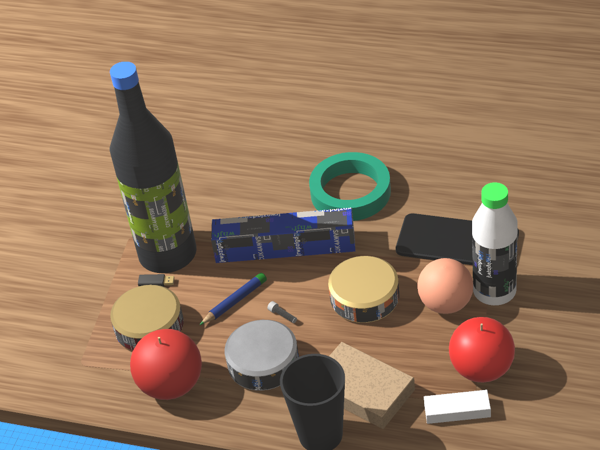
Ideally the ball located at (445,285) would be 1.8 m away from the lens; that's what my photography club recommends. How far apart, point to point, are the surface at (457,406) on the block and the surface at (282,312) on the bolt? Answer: 0.26 m.
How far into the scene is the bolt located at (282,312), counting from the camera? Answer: 1.69 m.
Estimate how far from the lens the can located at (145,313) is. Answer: 1.67 m.
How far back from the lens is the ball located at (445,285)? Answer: 1.63 m.
